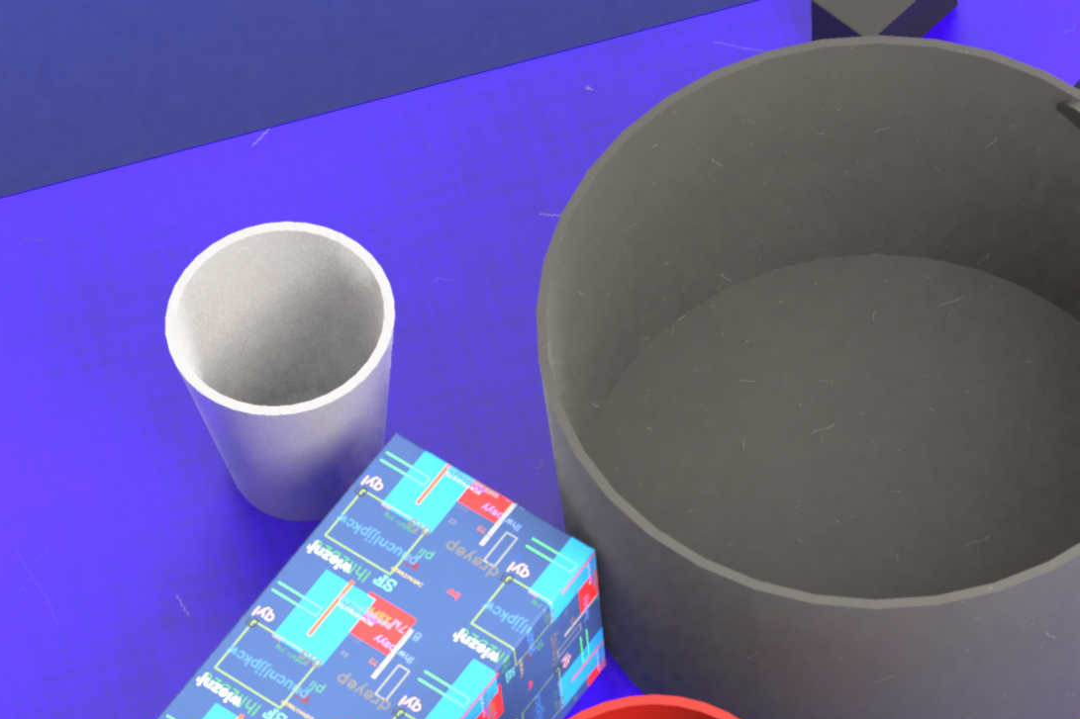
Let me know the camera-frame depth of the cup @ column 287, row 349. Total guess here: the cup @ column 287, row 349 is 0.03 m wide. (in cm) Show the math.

Actual size ~ 6.5 cm
Opposite edges: (201, 414), (393, 318)
Apparent size = sqrt((393 - 201)**2 + (414 - 318)**2) = 215 px
Focal length ~ 4640 px
Depth = focal length * actual size / apparent size = 4640 * 6.5 / 215 = 140.3 cm
